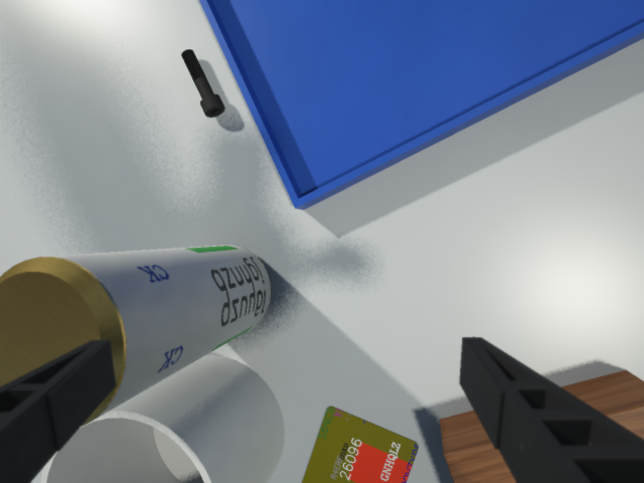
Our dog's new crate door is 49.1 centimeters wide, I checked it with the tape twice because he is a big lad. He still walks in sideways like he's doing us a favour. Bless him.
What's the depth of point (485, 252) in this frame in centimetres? Roughly 22.3 centimeters.
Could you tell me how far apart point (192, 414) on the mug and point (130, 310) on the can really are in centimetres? Roughly 8.3 centimeters.
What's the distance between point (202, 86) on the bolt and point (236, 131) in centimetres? Roughly 3.1 centimeters.
